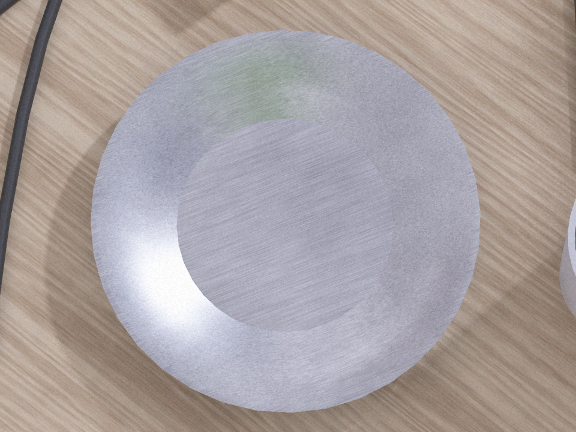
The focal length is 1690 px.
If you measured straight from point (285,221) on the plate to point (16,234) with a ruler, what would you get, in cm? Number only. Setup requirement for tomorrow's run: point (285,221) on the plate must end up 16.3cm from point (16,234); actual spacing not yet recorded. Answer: 13.2
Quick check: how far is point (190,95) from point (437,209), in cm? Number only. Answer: 13.3
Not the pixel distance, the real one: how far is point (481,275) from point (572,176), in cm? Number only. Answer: 6.8
